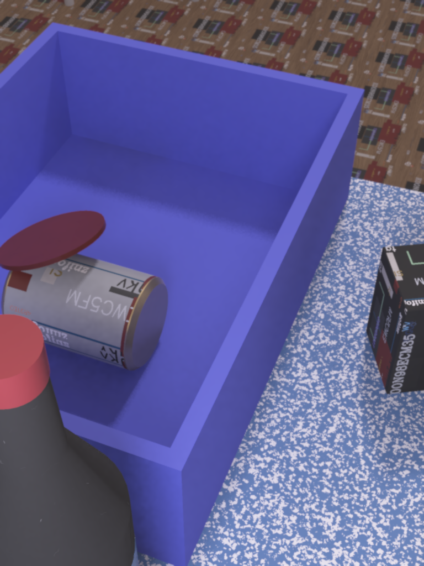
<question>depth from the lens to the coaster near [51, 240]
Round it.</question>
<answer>Roughly 0.65 meters.</answer>
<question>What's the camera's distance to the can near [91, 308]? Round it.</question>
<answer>Roughly 0.63 meters.</answer>
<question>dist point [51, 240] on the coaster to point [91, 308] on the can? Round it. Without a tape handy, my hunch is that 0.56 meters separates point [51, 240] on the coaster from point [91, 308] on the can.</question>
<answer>Roughly 0.06 meters.</answer>
